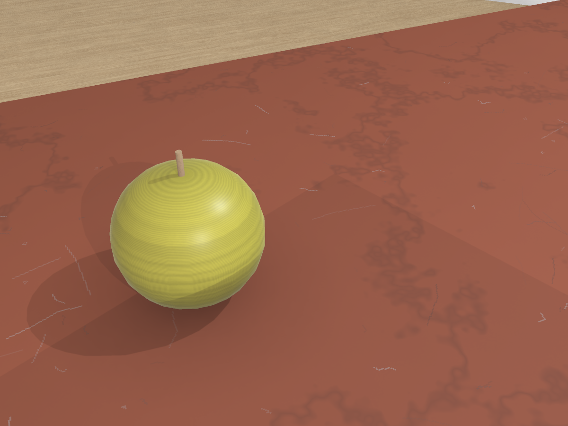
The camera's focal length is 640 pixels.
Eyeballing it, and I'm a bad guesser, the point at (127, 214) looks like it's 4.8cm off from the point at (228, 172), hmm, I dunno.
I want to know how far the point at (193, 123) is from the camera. 38.1cm, roughly.
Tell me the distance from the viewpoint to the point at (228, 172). About 24.8cm.
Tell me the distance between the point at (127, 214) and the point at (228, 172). Straight line: 4.2cm.
